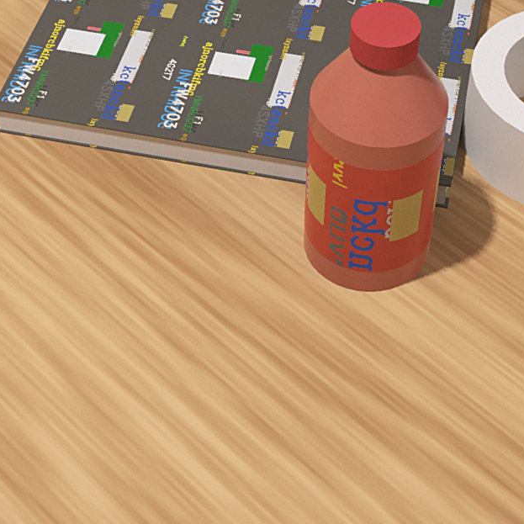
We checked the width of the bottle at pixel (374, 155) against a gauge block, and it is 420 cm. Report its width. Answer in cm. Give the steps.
420 cm can't be right, so I'll go by the picture.
Depth ≈ 62.6 cm
Edges: (308, 143), (442, 150)
Apparent size = sqrt((442 - 308)^2 + (150 - 143)^2) = 134 px
Focal length ≈ 1380 px
Real size = depth * apparent size / focal length = 62.6 * 134 / 1380 = 6.1 cm
